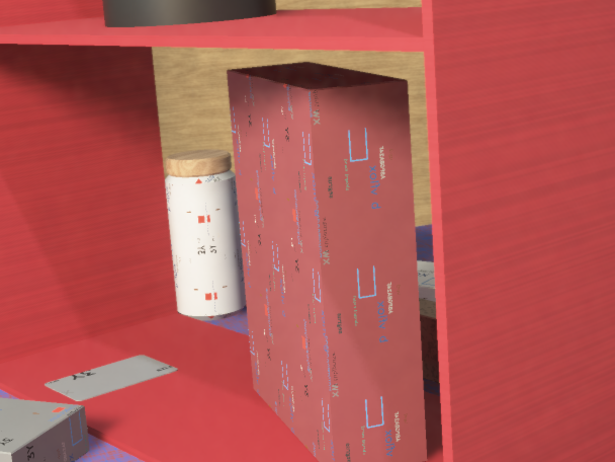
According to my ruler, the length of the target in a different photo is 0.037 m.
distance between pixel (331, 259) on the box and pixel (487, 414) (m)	0.155
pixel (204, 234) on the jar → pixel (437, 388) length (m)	0.274
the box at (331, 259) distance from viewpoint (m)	0.67
